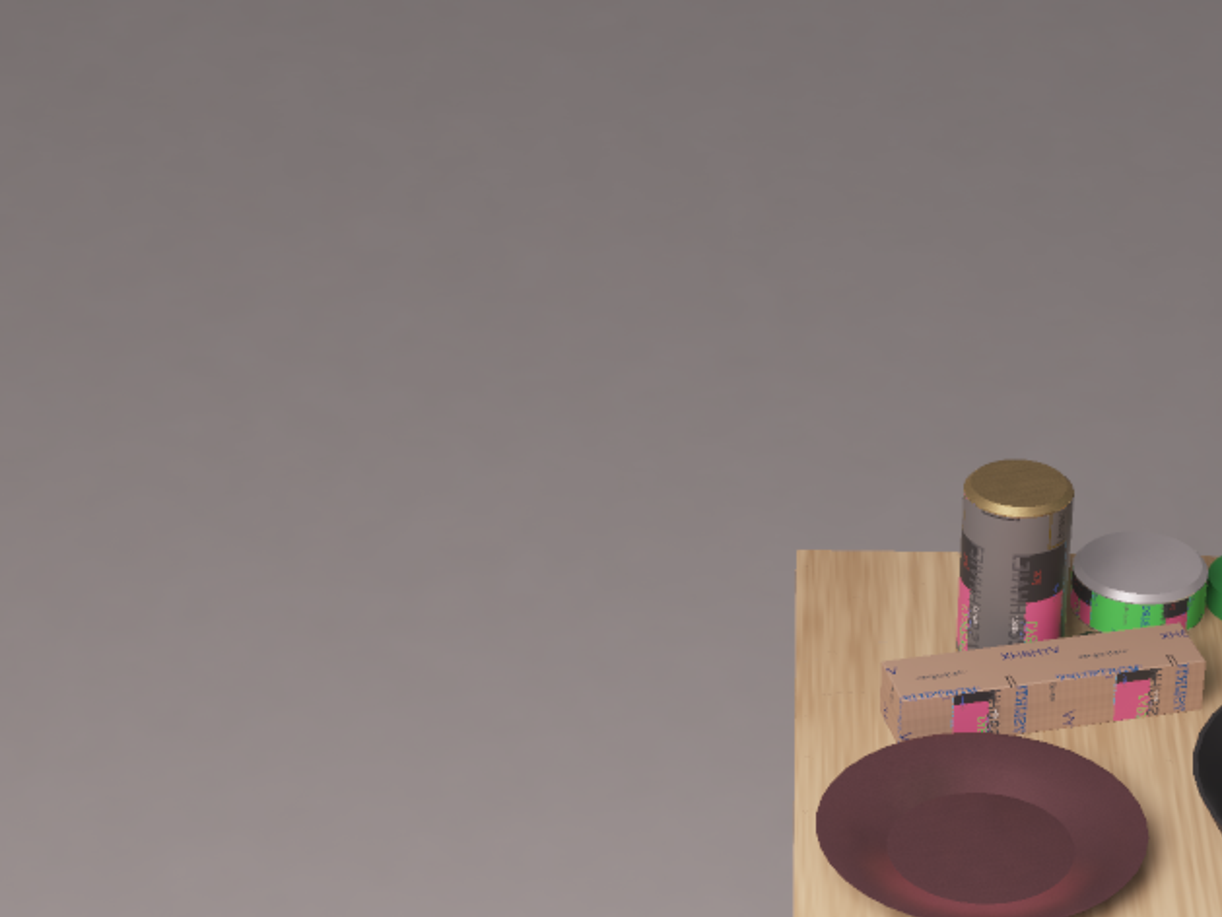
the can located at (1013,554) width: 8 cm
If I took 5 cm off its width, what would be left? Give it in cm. 3
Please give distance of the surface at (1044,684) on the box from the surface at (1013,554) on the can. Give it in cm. 10
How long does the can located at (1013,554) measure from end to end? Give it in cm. 14
